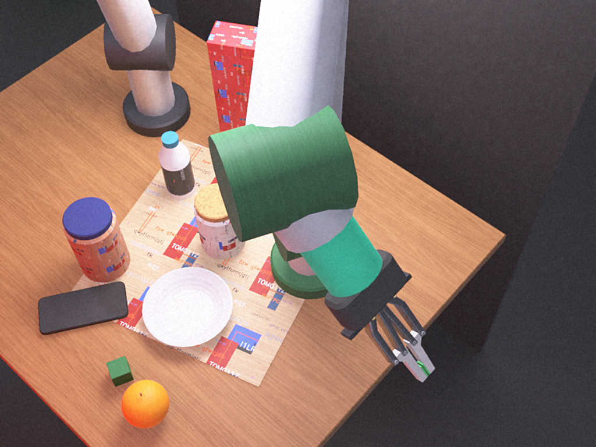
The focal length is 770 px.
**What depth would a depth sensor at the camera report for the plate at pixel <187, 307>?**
1336mm.

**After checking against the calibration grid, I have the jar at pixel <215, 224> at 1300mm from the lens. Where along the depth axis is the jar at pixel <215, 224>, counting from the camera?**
1300mm.

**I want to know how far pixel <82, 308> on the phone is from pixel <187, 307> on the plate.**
182mm.

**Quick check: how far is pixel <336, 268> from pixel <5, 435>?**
1453mm.

